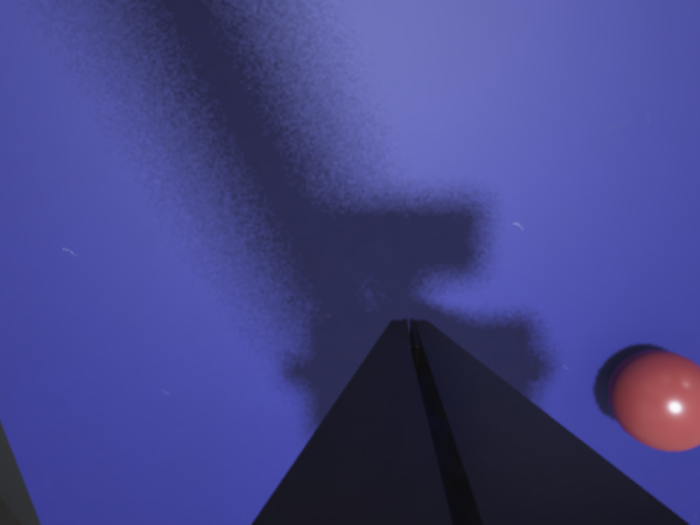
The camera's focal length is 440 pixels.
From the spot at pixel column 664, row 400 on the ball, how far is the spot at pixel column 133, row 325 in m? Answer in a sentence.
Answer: Taking depth into account, the spot at pixel column 664, row 400 on the ball and the spot at pixel column 133, row 325 are 0.23 meters apart.
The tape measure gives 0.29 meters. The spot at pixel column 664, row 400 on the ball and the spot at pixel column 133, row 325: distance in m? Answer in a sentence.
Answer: The distance from the spot at pixel column 664, row 400 on the ball to the spot at pixel column 133, row 325 is 0.29 meters.
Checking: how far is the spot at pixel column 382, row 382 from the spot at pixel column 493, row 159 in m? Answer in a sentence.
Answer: As the crow flies, the spot at pixel column 382, row 382 to the spot at pixel column 493, row 159 is 0.15 meters.
